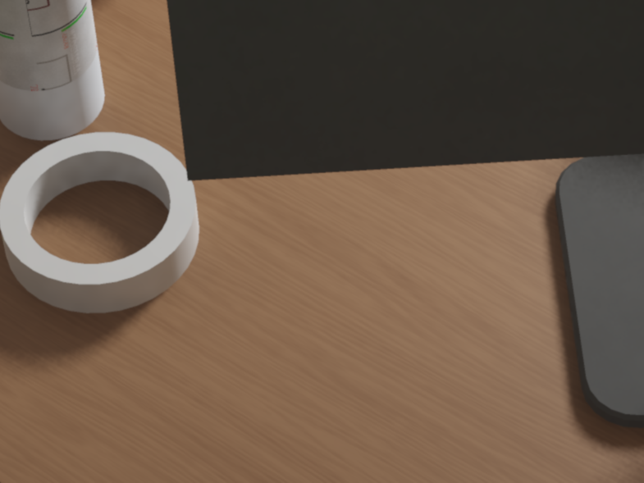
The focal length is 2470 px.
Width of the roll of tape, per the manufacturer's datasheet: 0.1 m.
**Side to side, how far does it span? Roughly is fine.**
0.1 m.

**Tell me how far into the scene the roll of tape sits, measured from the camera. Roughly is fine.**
1.2 m.

